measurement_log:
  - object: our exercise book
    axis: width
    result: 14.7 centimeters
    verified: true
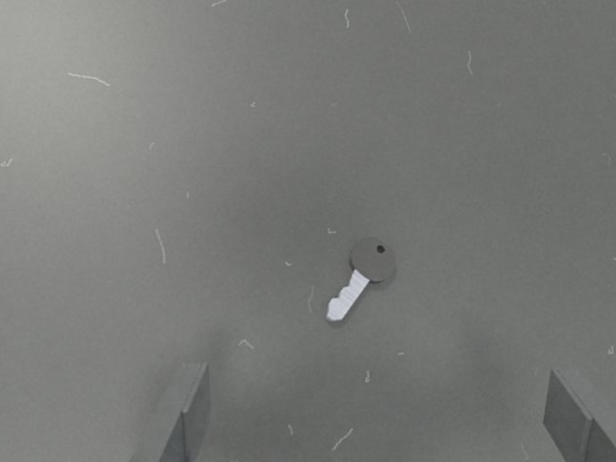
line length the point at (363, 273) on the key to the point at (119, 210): 10.6 centimeters.
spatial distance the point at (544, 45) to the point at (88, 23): 26.2 centimeters.
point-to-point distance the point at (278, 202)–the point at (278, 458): 10.7 centimeters.
